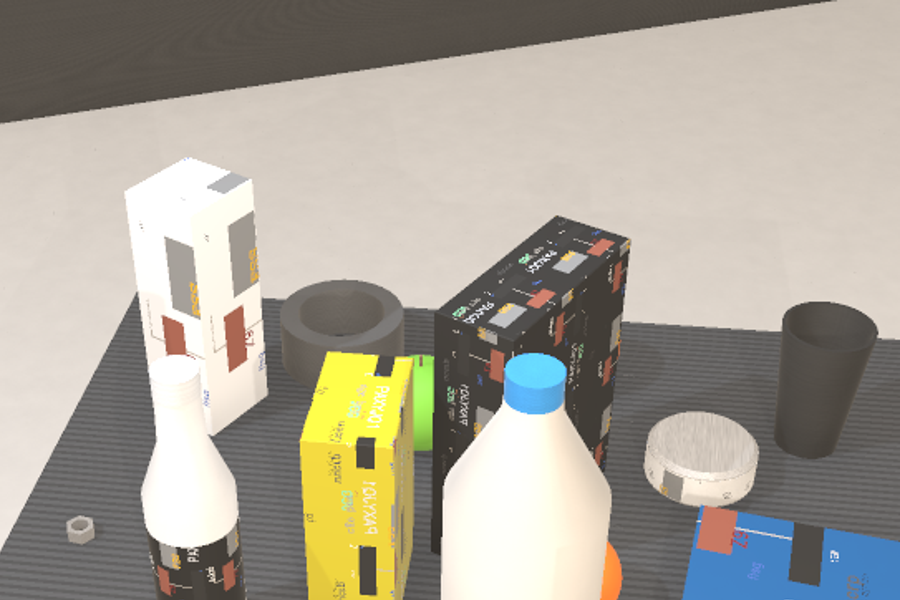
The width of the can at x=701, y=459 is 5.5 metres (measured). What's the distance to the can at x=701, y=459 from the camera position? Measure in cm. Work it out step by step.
5.5 metres can't be right, so I'll go by the picture.
Actual size ~ 8.1 cm
Endpoints: (647, 453), (754, 466)
Apparent size = sqrt((754 - 647)**2 + (466 - 453)**2) = 108 px
Focal length ~ 1370 px
Depth = focal length * actual size / apparent size = 1370 * 8.1 / 108 = 102.8 cm
